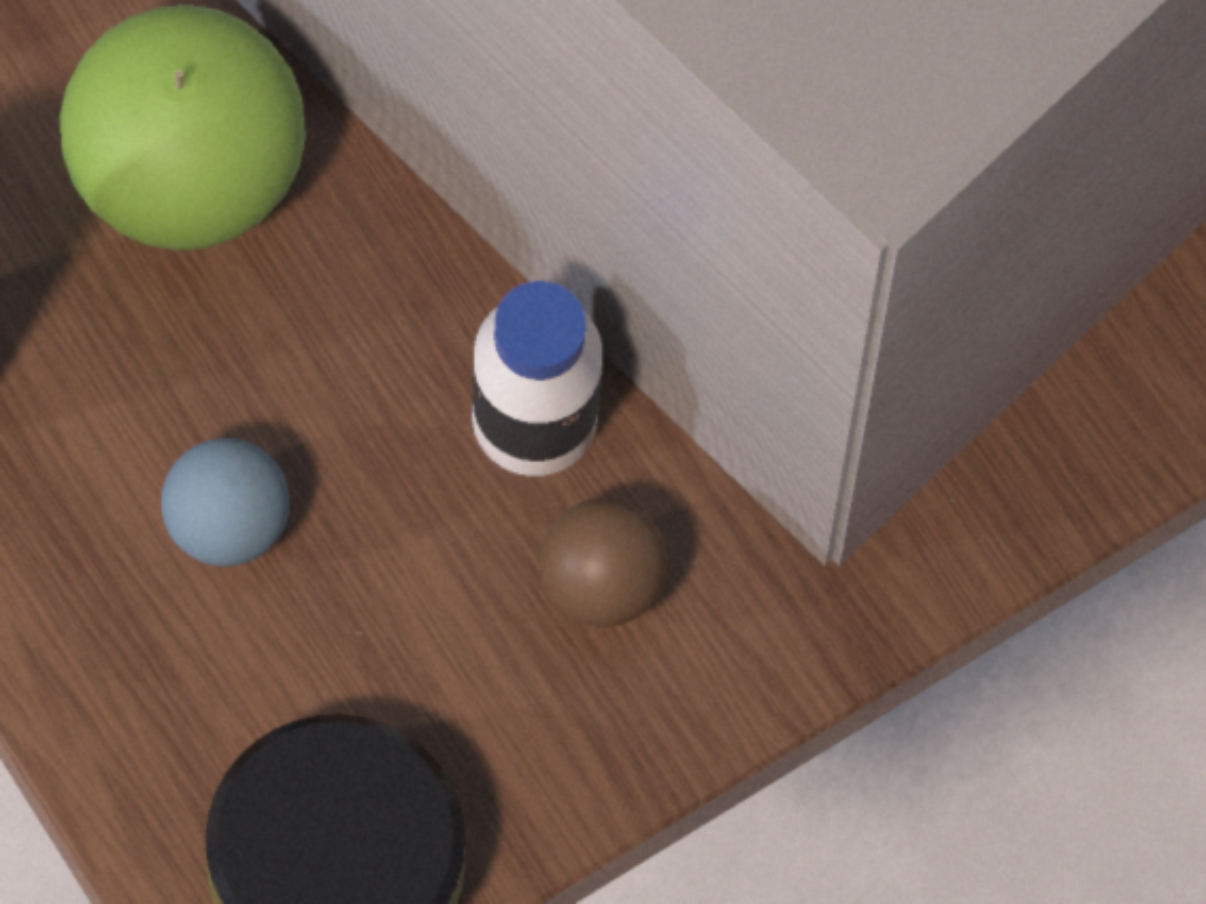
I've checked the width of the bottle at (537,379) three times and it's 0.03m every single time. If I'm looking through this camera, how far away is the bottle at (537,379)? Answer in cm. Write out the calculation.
Actual span ≈ 3.0 cm (given)
Edges: (475, 378), (600, 378)
Span in the image = 600 − 475 = 125 px
Focal length ≈ 7220 px
Depth = focal length × actual span ÷ span in the image = 7220 × 3.0 ÷ 125 = 173.3 cm
